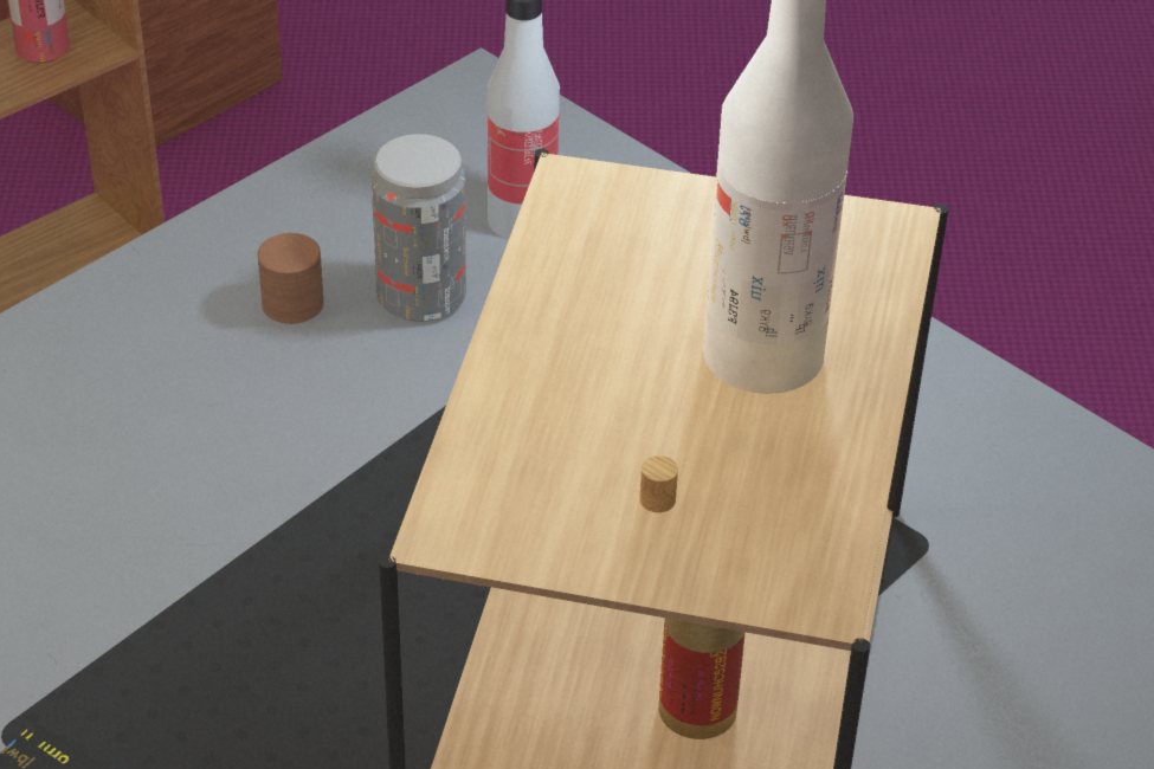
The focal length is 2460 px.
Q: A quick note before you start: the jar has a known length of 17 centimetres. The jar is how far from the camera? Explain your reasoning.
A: Physical size = 17.0 cm (from the question)
Edges: (417, 134), (420, 321)
Size in the image = √((420 - 417)² + (321 - 134)²) = 187 px
Depth = focal length · physical size / size in the image = 2460 · 17.0 / 187 = 223.6 cm
